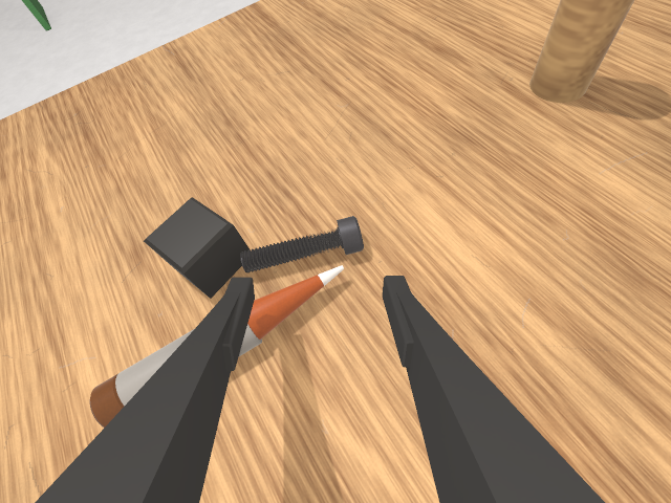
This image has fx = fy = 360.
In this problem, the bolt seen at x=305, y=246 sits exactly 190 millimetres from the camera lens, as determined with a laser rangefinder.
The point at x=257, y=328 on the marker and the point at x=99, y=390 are 73 millimetres apart.
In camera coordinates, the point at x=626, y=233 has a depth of 185 millimetres.
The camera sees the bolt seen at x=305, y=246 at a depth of 190 millimetres.
